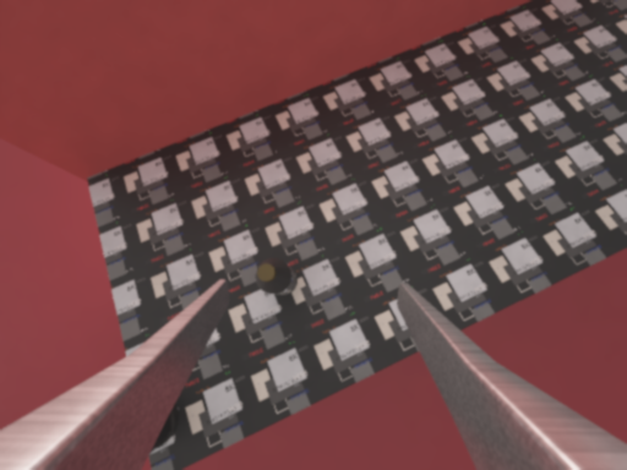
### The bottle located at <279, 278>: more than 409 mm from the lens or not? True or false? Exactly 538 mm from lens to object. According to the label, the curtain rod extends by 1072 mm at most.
true

